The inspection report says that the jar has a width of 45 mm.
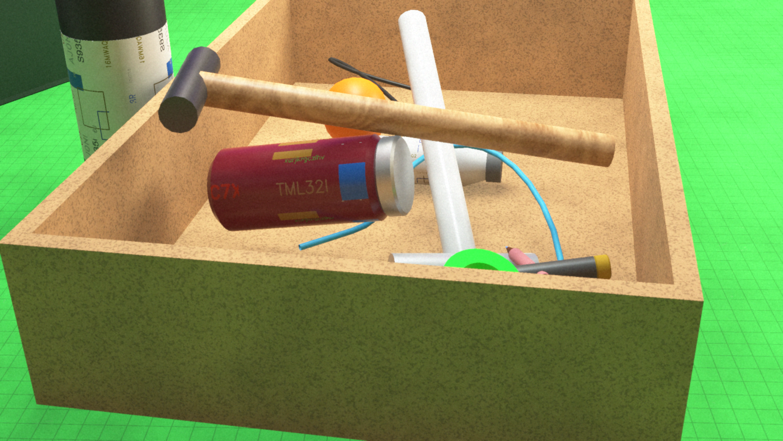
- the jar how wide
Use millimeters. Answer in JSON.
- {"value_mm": 45}
